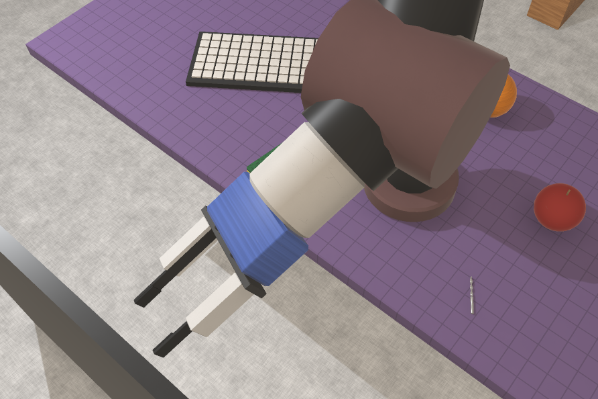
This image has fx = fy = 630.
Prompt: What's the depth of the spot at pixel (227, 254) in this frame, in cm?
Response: About 49.6 centimeters.

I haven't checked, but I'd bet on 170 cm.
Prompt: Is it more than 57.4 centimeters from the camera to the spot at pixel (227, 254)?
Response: No.

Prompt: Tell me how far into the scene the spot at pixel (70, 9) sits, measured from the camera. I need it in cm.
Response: Close to 239.9 centimeters.

